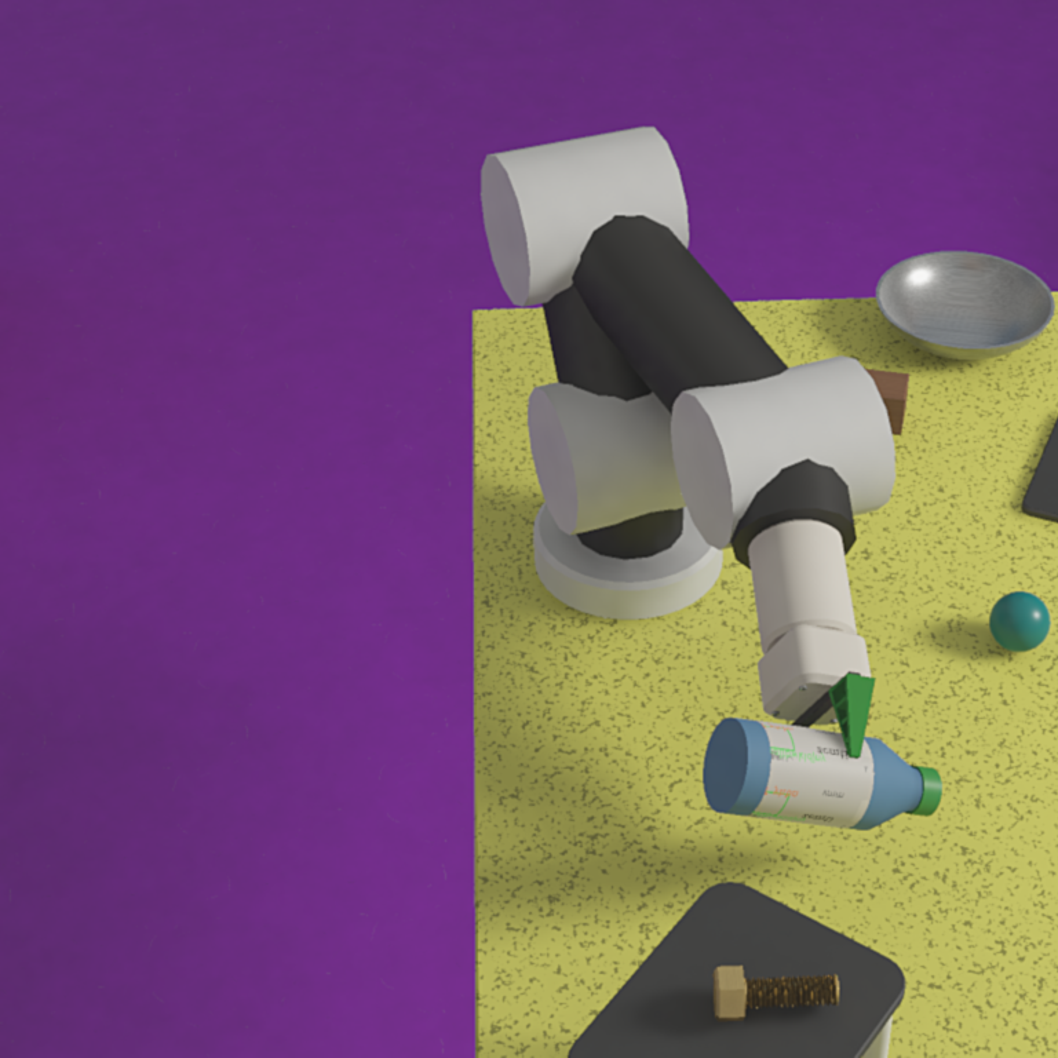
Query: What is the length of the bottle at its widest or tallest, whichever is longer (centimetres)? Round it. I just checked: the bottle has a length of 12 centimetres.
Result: It's 12 centimetres long.
